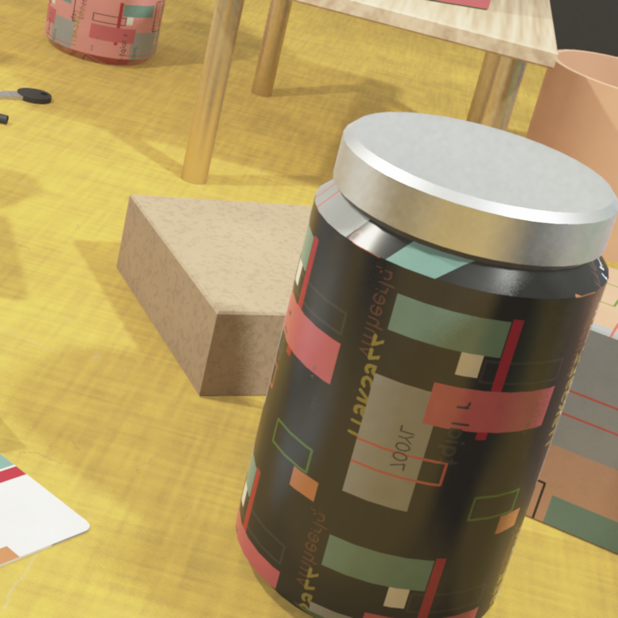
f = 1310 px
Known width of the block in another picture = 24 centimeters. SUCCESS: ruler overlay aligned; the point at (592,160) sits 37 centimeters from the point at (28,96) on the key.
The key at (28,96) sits 87 centimeters from the camera.
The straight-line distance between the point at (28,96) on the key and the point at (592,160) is 37 centimeters.
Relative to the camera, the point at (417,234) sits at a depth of 38 centimeters.
